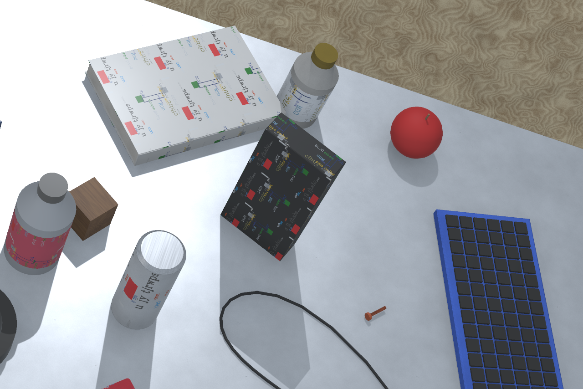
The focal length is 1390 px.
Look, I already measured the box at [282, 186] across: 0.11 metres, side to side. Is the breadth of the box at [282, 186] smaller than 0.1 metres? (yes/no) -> no
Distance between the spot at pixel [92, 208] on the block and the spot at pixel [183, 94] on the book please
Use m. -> Straight-line distance, the spot at pixel [92, 208] on the block to the spot at pixel [183, 94] on the book: 0.26 metres.
